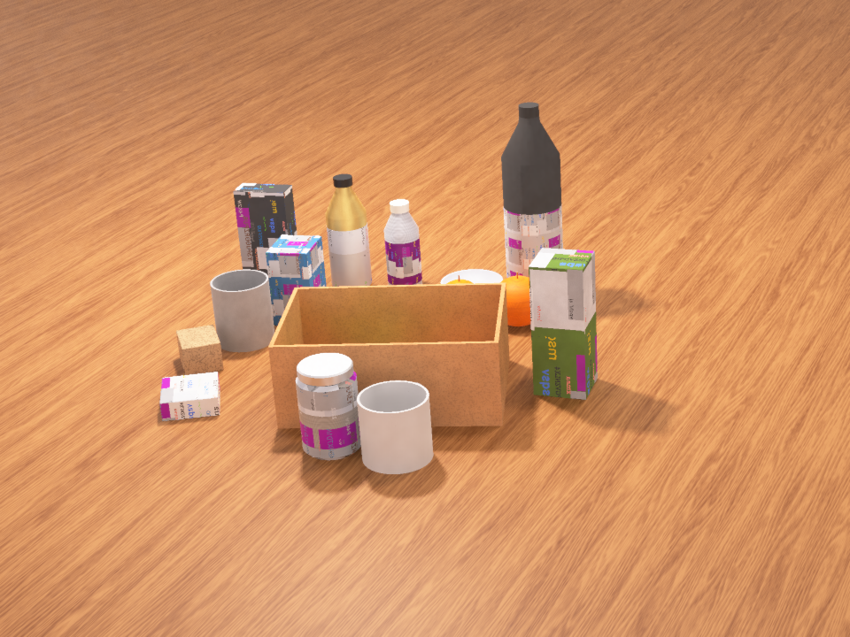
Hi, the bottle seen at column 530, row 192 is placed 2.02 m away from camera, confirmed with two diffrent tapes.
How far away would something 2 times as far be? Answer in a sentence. That would be 4.04 m.
